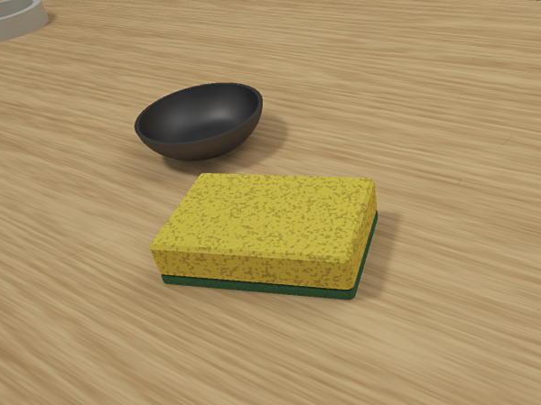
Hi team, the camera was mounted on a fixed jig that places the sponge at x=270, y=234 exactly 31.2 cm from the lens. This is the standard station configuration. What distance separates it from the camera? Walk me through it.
Depth ≈ 31.2 cm (from the question)
There's nothing to calculate: the depth is 31.2 cm.
